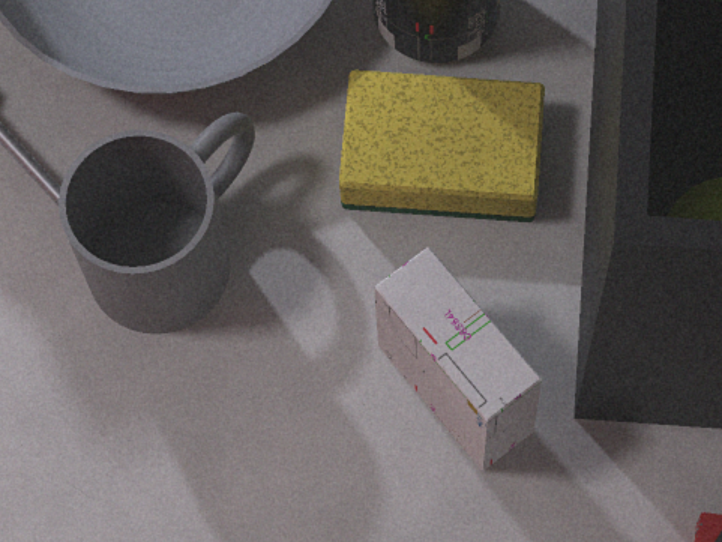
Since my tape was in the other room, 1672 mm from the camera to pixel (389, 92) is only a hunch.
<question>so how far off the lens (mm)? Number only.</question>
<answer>998</answer>
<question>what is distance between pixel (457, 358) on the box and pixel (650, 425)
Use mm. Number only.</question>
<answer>121</answer>
